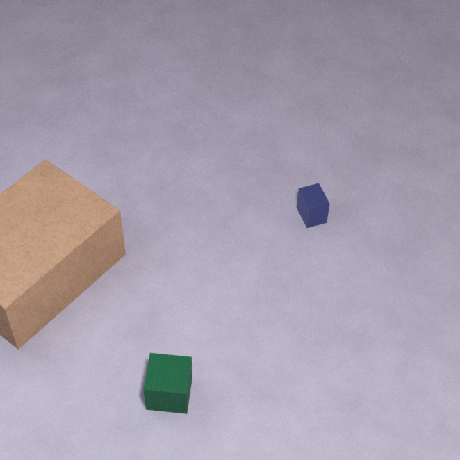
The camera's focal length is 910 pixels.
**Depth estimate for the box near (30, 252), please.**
Roughly 113 centimetres from the viewpoint.

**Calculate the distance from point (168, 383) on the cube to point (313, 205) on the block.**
The distance is about 34.1 centimetres.

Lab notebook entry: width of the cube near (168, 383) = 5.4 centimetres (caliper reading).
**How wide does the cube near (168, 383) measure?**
5.4 centimetres

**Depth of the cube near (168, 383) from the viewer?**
The depth is 106.8 centimetres.

